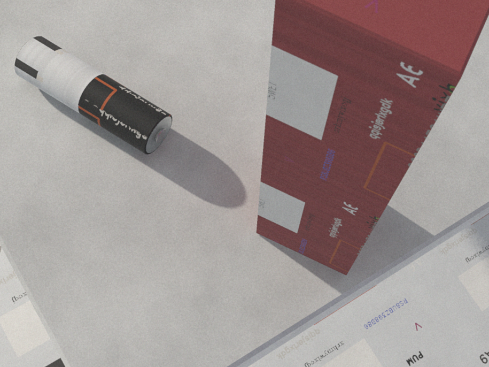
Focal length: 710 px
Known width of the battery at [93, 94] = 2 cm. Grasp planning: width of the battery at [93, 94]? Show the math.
Real span = 2.0 cm (as stated)
So the width is 2.0 cm.
